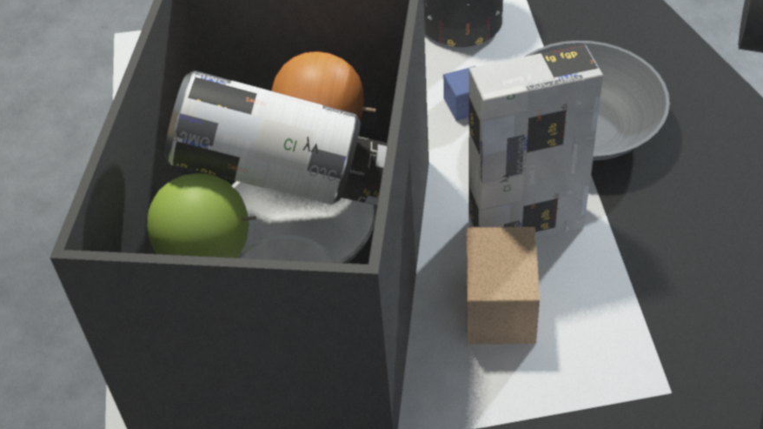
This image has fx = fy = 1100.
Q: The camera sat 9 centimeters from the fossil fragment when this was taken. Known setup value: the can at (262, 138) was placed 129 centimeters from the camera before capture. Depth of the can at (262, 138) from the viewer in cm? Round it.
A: The depth is 129 centimeters.
